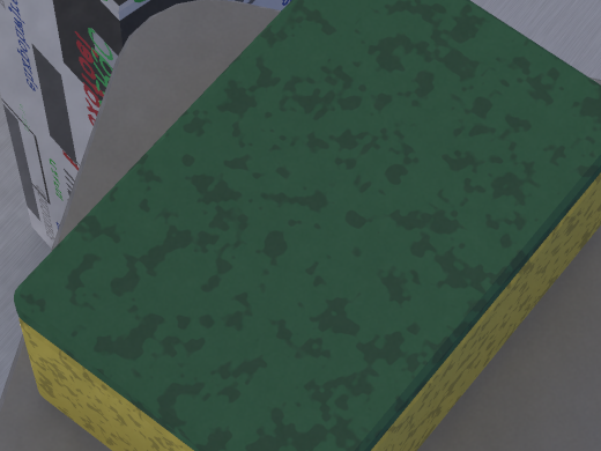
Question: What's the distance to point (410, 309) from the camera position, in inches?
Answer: 11.9 inches

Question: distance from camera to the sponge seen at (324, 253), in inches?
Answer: 12 inches

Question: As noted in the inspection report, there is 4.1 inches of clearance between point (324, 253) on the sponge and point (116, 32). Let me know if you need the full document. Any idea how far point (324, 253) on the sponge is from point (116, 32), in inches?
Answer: 4.1 inches

